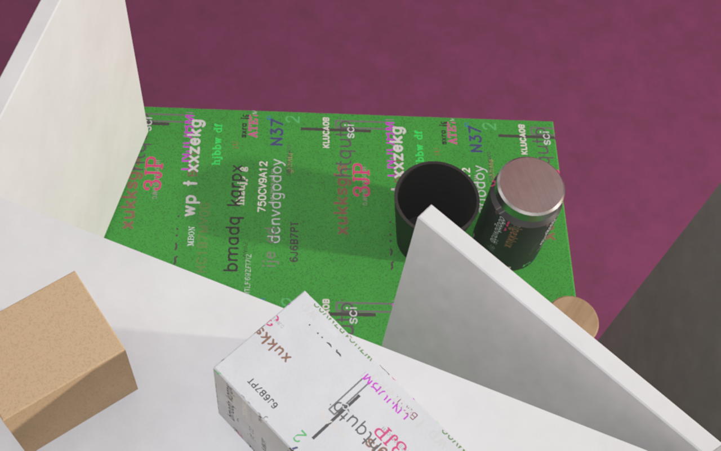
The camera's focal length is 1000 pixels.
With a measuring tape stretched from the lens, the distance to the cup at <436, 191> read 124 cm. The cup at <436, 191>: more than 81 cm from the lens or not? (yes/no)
yes
